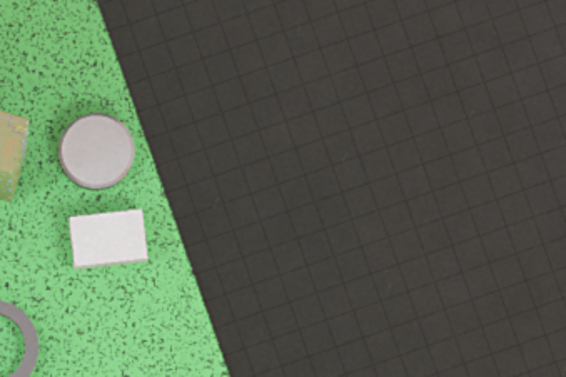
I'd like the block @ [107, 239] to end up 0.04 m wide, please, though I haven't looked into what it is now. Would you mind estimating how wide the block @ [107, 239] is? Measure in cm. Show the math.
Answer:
Distance ≈ 376.3 cm
Opposite edges: (105, 215), (110, 264)
Span in the image = √((110 - 105)² + (264 - 215)²) = 49 px
Focal length ≈ 3410 px
Actual span = distance × span in the image / focal length = 376.3 × 49 / 3410 = 5.4 cm
